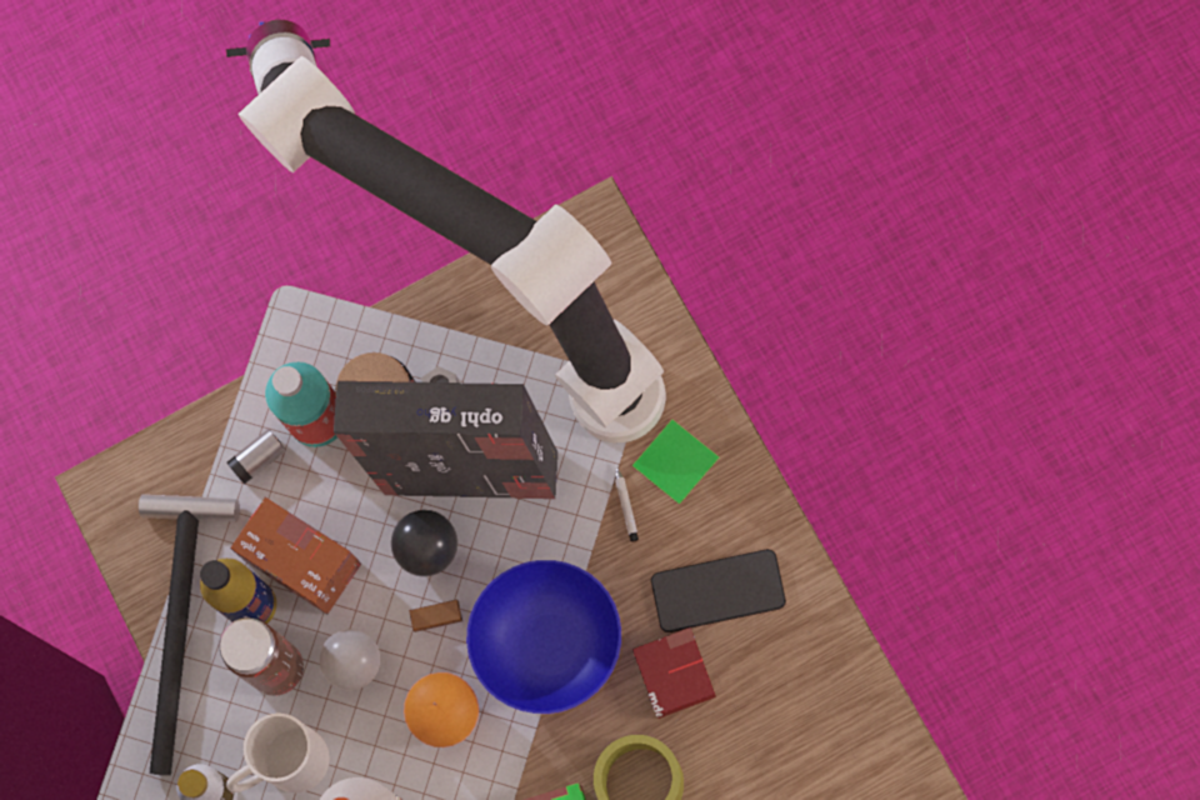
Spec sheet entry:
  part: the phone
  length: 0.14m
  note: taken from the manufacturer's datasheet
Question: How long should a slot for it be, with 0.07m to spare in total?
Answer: 0.21m

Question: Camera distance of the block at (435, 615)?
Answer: 3.08m

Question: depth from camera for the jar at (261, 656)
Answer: 2.95m

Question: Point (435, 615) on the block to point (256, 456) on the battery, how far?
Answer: 0.27m

